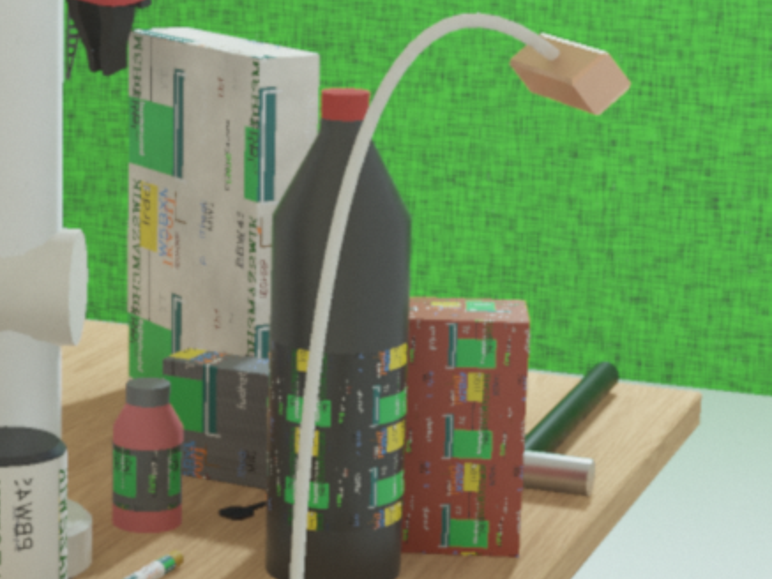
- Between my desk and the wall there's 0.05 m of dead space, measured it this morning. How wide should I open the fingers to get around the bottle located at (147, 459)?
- The bottle located at (147, 459): about 0.05 m.
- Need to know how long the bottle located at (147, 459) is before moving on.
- My estimate is 0.1 m.
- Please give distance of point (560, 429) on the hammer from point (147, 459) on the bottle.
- That's roughly 0.37 m.
